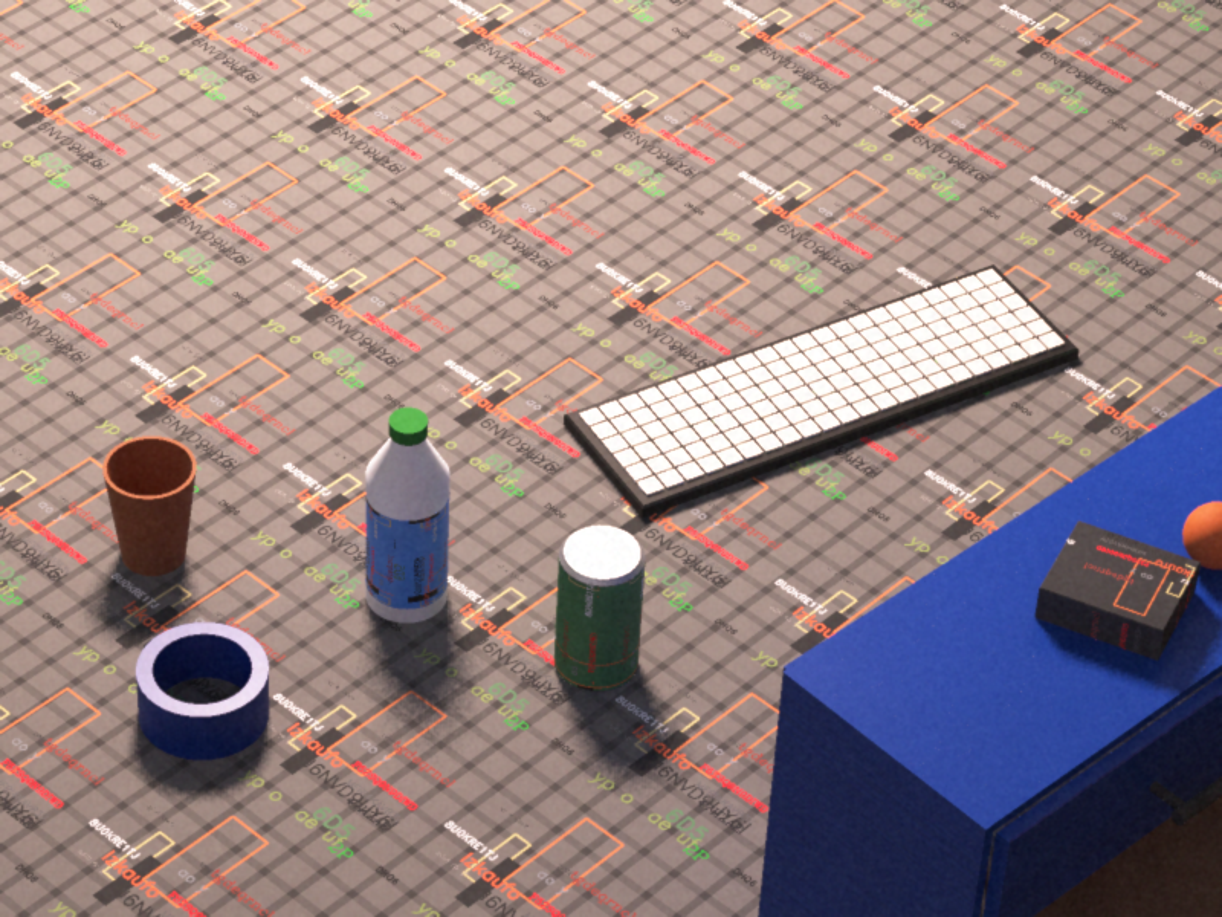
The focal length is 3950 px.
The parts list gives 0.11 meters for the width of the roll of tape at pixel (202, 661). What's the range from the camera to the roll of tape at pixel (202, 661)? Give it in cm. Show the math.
Physical span = 11.0 cm (as stated)
Endpoints: (138, 691), (268, 691)
Span in pixels = 268 - 138 = 130 px
Distance from the camera = focal length * physical span / span in pixels = 3950 * 11.0 / 130 = 334.2 cm
